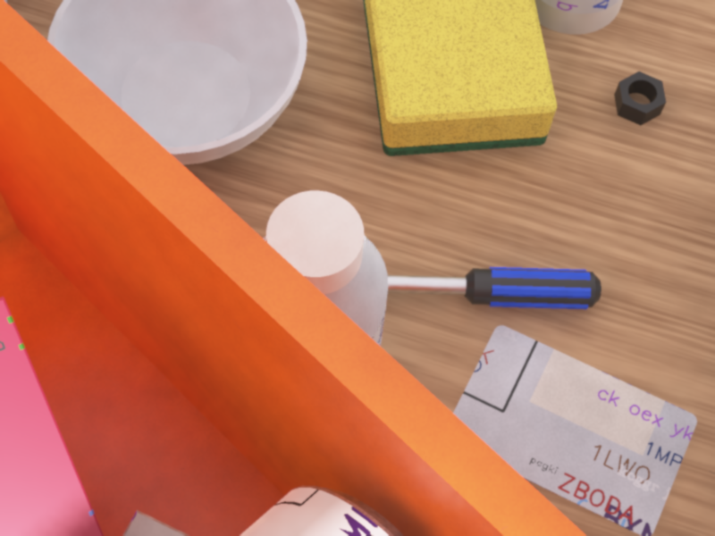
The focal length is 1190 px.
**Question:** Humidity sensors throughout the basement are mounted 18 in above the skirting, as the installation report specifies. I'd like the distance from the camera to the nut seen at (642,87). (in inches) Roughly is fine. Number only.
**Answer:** 21

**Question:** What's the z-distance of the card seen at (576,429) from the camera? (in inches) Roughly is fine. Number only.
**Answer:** 18

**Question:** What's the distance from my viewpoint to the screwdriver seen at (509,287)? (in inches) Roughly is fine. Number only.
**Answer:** 18

